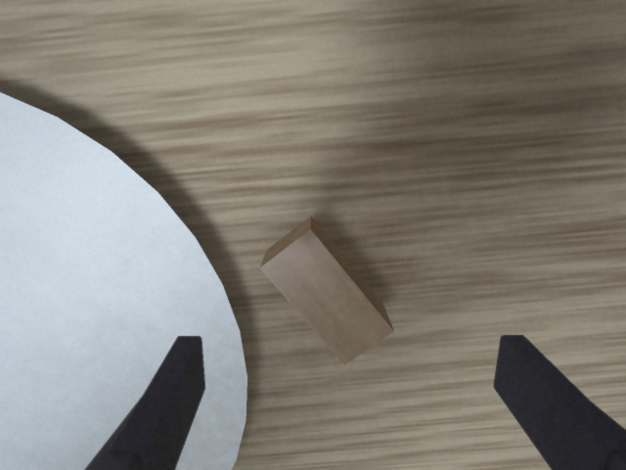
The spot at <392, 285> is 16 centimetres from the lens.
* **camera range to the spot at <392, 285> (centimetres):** 16
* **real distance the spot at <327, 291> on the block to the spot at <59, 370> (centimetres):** 12
